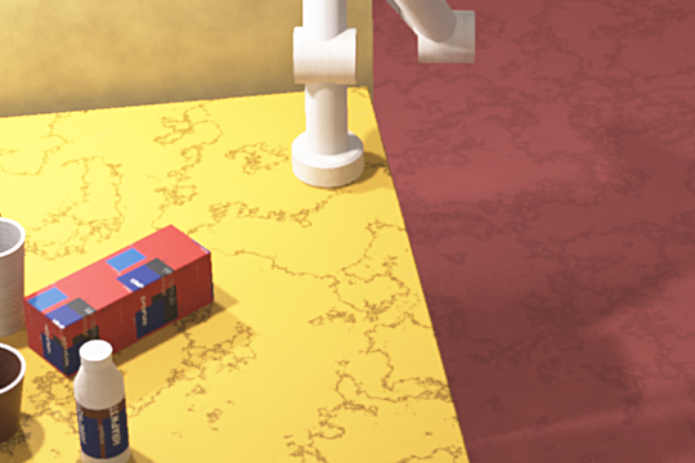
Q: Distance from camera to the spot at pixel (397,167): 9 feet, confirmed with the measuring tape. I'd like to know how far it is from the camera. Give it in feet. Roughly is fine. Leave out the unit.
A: 9
